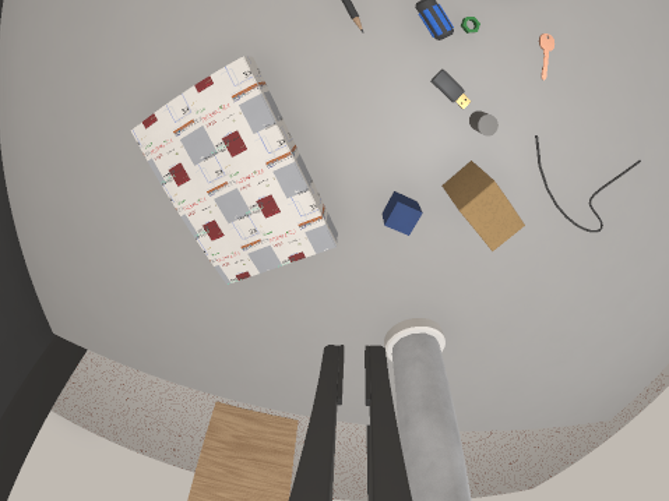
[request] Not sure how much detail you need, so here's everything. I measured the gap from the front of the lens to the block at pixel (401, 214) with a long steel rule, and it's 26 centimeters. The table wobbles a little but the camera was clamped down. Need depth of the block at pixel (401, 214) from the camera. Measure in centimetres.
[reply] The camera is 26 centimeters from the block at pixel (401, 214).
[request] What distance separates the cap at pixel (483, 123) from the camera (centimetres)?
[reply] That's 21.7 centimeters.
